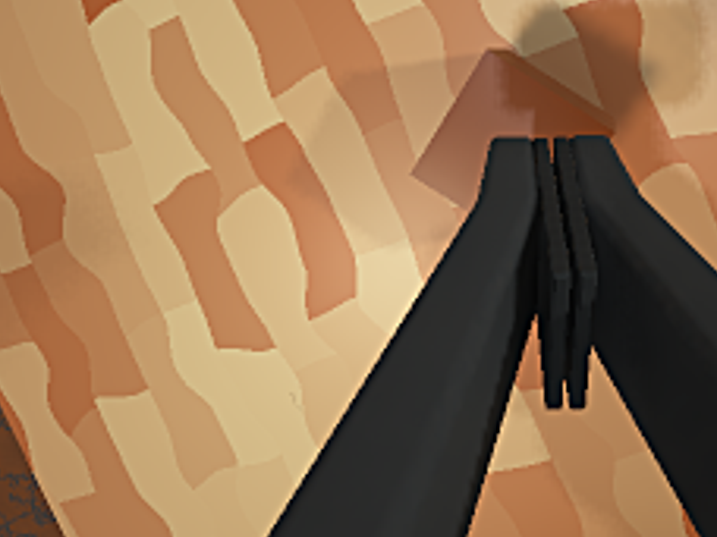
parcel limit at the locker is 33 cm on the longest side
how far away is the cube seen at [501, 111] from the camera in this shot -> The distance between the lens and the cube seen at [501, 111] is 18 cm.
